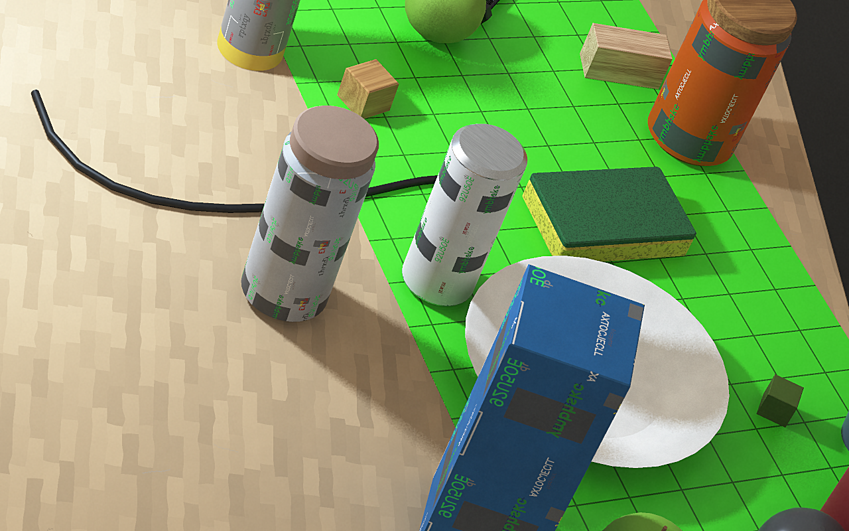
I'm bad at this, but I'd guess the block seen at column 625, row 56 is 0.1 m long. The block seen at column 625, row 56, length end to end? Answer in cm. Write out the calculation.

Distance: about 176.1 cm
Opposite edges: (581, 49), (670, 63)
Span in pixels = sqrt((670 - 581)^2 + (63 - 49)^2) = 90 px
Focal length: about 2190 px
True span = distance * span in pixels / focal length = 176.1 * 90 / 2190 = 7.2 cm
